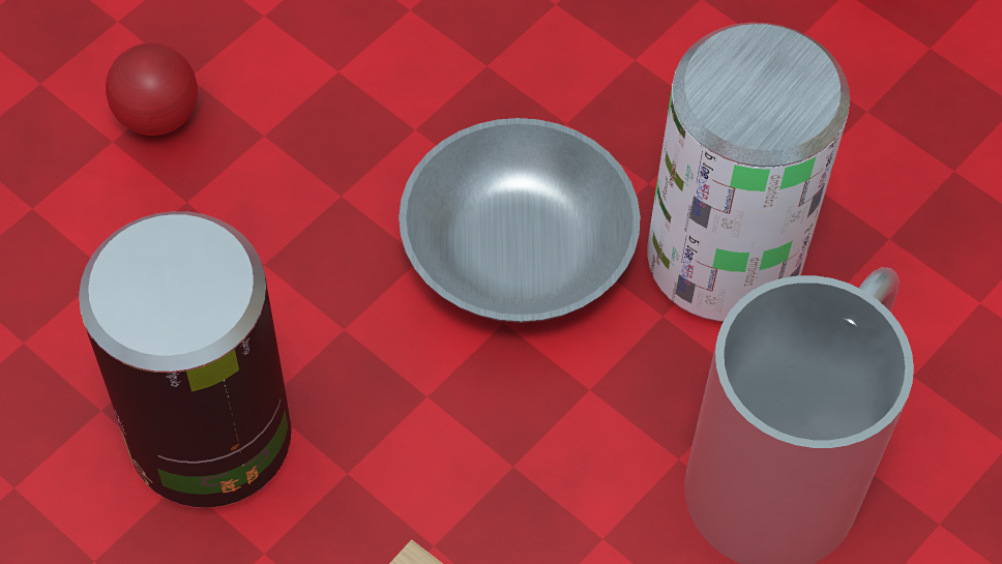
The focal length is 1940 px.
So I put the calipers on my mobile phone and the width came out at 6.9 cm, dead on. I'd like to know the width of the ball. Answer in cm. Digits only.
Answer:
4
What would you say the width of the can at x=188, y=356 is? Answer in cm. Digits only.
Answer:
6
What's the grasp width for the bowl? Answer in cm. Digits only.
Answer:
10
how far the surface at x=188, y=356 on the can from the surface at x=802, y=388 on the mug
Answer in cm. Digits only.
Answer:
25
